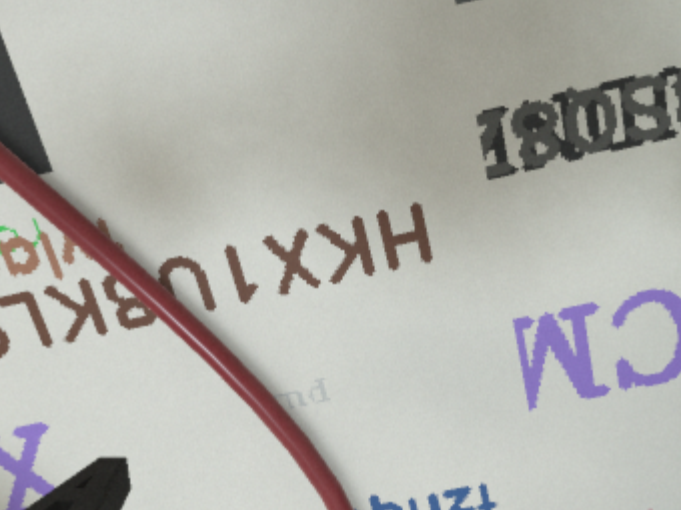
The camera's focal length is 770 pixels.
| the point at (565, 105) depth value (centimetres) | 18.3 |
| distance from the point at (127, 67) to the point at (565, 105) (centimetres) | 10.4 |
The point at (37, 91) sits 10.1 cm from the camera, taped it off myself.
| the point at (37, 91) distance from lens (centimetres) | 10.1 |
